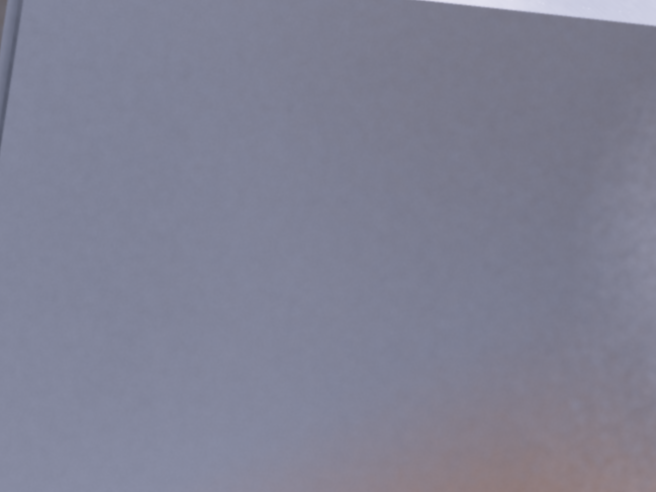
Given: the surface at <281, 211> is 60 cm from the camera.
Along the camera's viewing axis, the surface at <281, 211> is 60 cm out.
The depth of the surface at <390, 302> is 62 cm.
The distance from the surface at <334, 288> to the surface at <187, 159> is 5.5 cm.
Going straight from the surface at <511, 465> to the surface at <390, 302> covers 6.5 cm.
